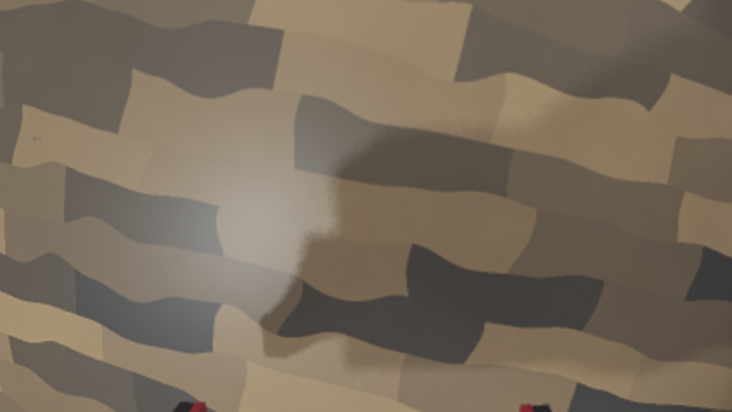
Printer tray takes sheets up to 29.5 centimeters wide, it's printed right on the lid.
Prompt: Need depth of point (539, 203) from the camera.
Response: 13.2 centimeters

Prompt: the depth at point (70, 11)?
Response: 13.6 centimeters

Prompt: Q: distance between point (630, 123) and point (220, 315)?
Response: 11.9 centimeters

